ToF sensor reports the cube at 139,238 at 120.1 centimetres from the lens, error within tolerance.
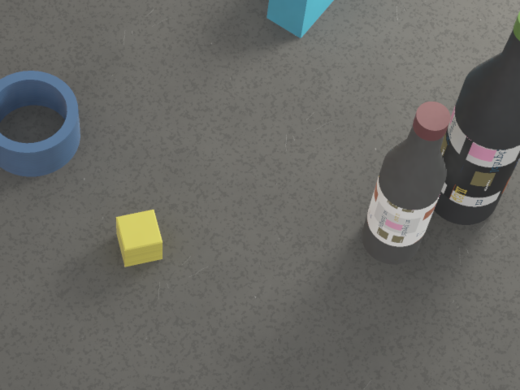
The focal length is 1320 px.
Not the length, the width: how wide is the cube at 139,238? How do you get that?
Depth ≈ 120.1 cm (from the question)
Edge pixels: (118, 242), (159, 233)
Apparent size = √((159 − 118)² + (242 − 233)²) = 42 px
Real size = depth × apparent size ÷ focal length = 120.1 × 42 ÷ 1320 = 3.8 cm
